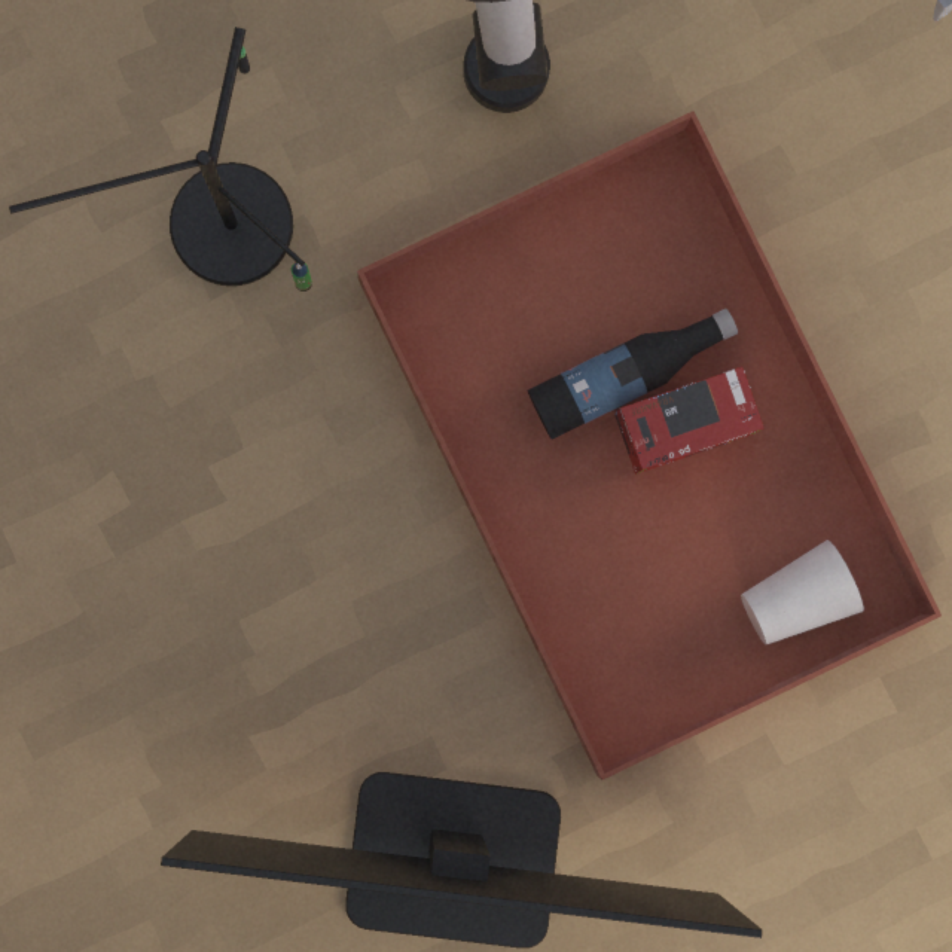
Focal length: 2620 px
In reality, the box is 0.2 ft wide.
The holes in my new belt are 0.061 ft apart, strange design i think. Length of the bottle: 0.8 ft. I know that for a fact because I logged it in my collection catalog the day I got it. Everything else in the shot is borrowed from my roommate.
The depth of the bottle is 9.7 ft.
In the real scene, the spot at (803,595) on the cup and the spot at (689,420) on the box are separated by 0.8 ft, point to point.
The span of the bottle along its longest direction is 0.8 ft.
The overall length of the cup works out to 0.4 ft.
